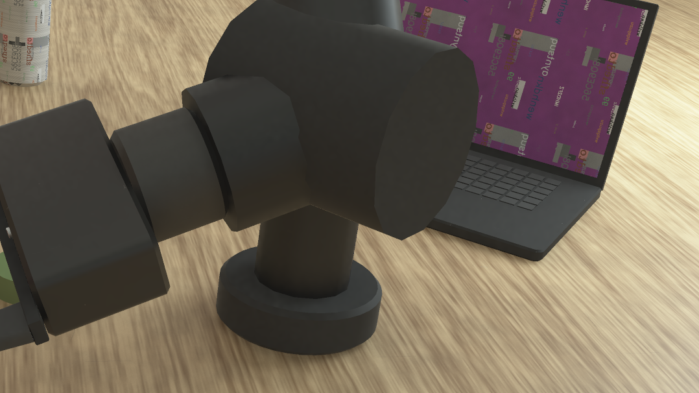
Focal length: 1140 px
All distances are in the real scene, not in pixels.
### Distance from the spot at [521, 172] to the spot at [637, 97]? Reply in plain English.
I get 519mm.

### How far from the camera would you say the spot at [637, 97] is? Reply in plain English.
Roughly 1700mm from the viewpoint.

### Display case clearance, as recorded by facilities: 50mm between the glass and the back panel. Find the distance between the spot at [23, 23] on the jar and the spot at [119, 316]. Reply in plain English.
About 556mm apart.

